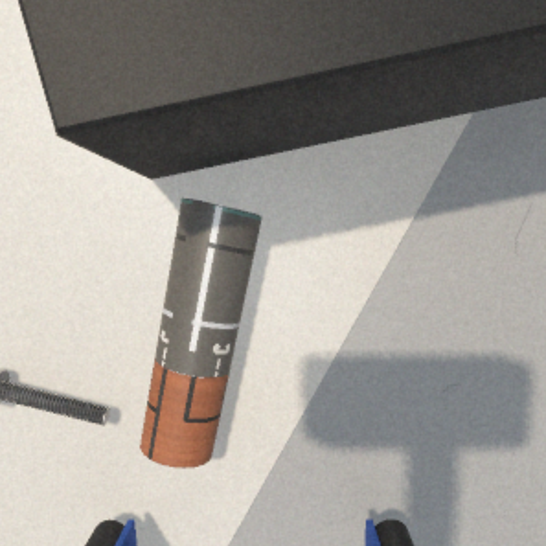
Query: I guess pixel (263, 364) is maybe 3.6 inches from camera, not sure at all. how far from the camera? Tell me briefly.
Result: Roughly 5.6 inches from the viewpoint.
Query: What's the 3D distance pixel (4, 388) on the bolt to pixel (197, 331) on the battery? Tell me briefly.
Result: They're about 2.4 inches apart.
